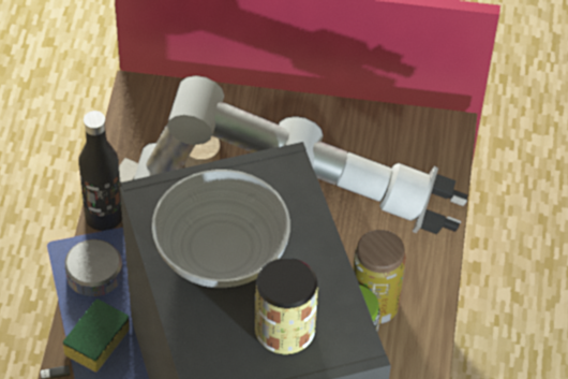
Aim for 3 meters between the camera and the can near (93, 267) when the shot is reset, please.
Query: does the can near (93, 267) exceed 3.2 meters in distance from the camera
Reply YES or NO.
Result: NO.
